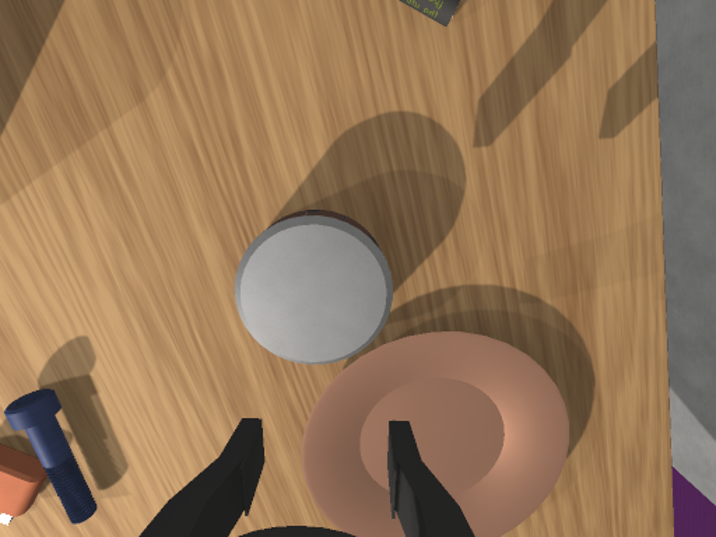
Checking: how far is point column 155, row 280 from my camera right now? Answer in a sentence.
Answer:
I'd say 22.6 cm.
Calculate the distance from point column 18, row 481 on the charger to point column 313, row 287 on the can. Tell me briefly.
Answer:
approx 24 cm
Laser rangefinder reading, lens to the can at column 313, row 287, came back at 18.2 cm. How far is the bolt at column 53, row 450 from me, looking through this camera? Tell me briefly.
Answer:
21.9 cm.
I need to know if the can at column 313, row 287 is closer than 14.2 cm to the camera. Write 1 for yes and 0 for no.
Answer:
0
